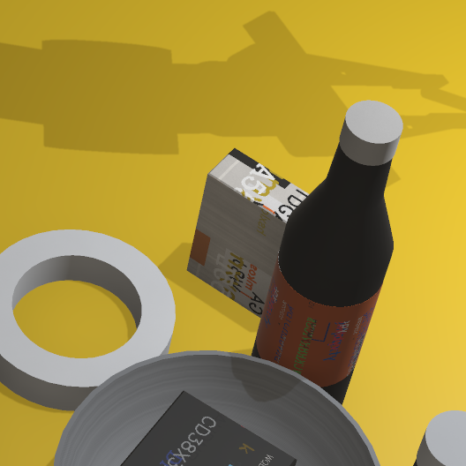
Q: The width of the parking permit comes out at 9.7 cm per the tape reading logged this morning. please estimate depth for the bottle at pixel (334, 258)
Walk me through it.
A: Physical size ~ 5.8 cm
Opposite edges: (285, 229), (388, 262)
Size in the image = sqrt((388 - 285)**2 + (262 - 229)**2) = 108 px
Focal length ~ 2080 px
Distance from the camera = focal length * physical size / size in the image = 2080 * 5.8 / 108 = 111.7 cm
